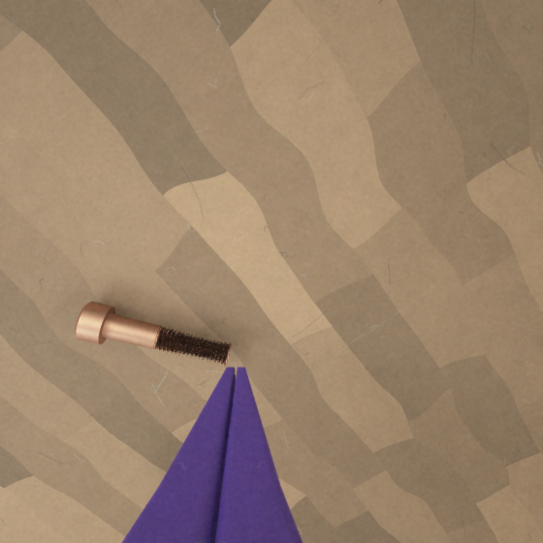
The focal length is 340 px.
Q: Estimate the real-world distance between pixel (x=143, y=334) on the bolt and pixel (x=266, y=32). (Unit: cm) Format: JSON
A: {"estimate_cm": 13.7}
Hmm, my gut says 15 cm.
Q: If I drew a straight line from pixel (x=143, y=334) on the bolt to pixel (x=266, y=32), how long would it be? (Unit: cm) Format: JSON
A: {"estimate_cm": 13.7}
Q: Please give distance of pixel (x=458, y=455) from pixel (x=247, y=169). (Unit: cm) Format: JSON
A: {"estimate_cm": 21.7}
